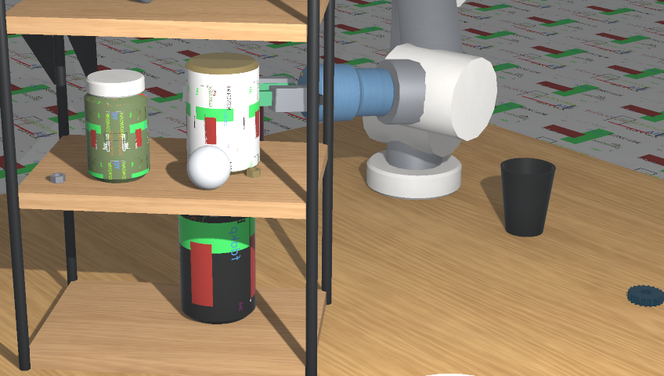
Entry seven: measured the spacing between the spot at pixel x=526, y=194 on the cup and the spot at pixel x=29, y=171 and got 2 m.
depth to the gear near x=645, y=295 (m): 1.3
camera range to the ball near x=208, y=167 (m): 1.1
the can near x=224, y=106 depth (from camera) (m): 1.1
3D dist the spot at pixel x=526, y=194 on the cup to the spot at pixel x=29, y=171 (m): 2
